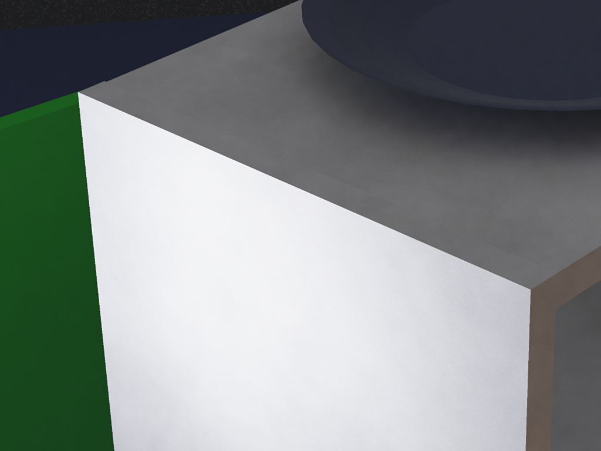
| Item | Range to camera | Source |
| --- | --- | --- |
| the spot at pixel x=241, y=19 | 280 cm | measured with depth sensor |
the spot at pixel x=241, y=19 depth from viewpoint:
280 cm
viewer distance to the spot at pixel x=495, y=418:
55 cm
